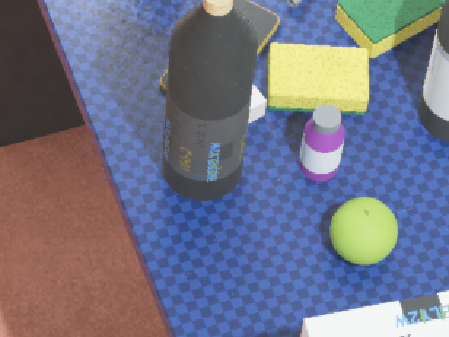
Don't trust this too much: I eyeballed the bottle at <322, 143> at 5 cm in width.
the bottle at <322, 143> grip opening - 4 cm
